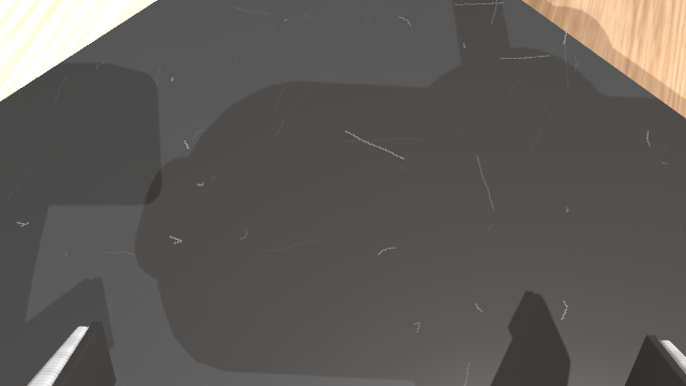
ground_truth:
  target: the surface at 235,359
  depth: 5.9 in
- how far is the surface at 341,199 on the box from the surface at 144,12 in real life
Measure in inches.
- 4.5 in
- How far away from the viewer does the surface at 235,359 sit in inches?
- 5.9 in
